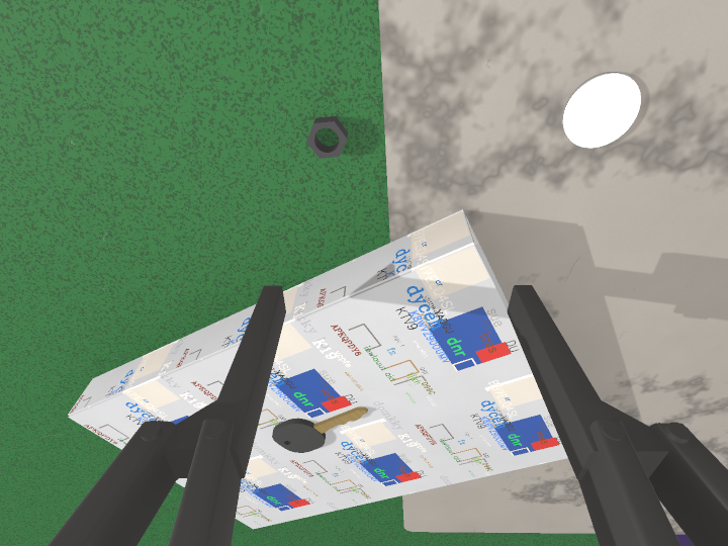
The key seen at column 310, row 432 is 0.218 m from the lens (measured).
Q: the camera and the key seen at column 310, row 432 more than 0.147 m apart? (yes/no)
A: yes
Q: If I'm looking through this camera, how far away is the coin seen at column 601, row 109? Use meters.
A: 0.14 m
